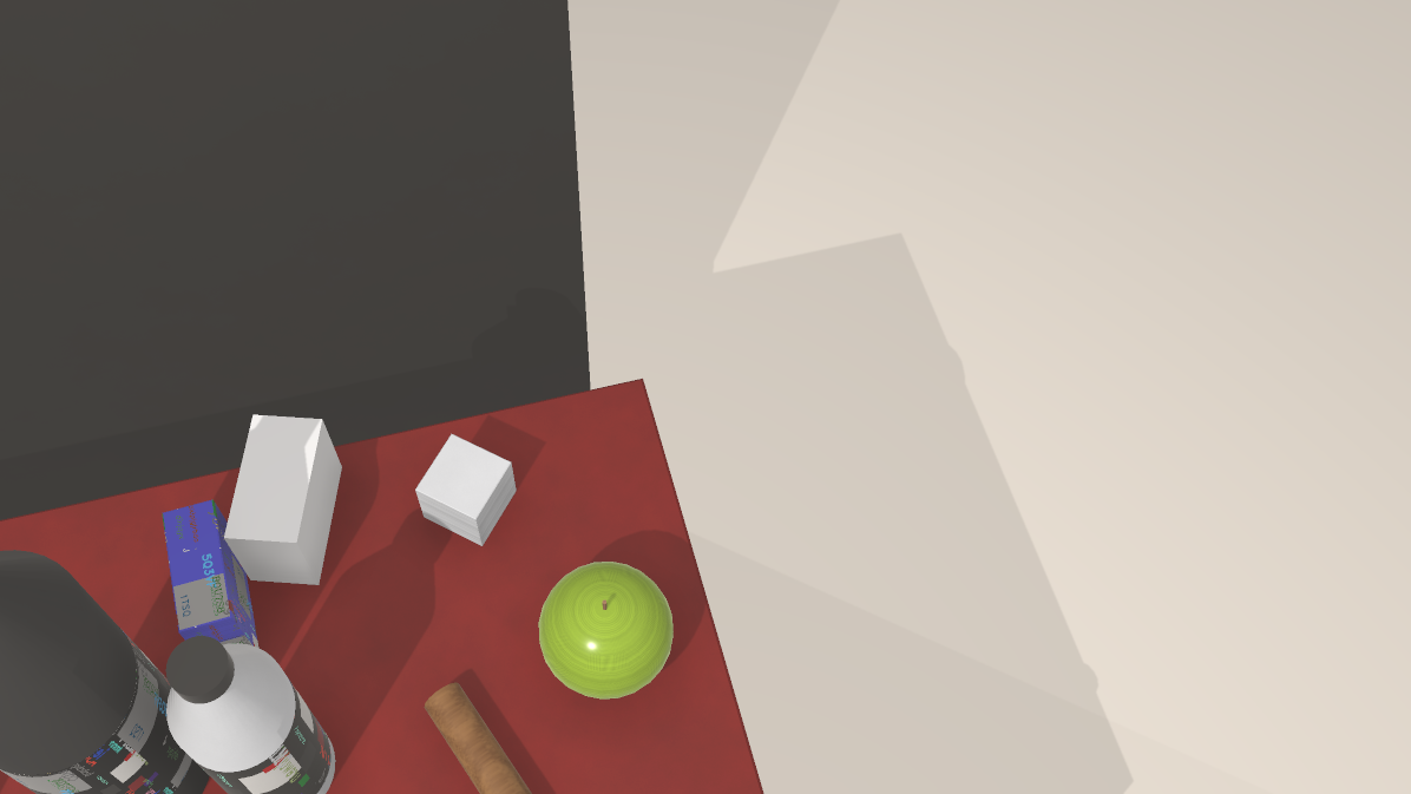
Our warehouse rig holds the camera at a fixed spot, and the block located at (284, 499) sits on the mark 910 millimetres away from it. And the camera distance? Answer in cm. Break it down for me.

Distance ≈ 91.0 cm (as stated)
Answer: 91.0 cm
